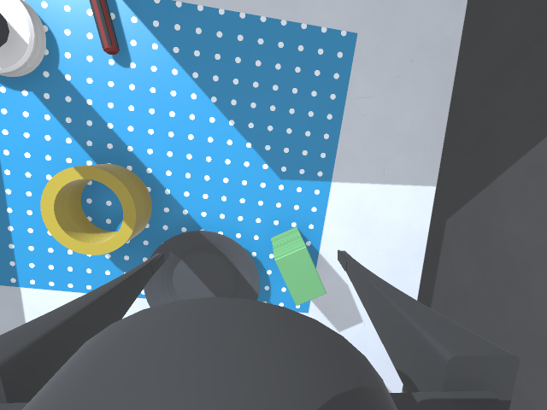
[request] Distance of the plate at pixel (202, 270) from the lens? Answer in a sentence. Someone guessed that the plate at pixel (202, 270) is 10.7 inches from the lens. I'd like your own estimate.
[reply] The plate at pixel (202, 270) has a depth from the camera of 14.9 inches.
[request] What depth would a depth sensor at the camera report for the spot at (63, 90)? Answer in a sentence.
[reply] The camera is separated from the spot at (63, 90) by 12.9 inches.
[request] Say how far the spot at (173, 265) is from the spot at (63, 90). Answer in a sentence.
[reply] The segment joining the spot at (173, 265) and the spot at (63, 90) has a length of 10 inches.
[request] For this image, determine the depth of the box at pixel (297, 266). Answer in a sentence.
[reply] The range from the camera to the box at pixel (297, 266) is 12 inches.
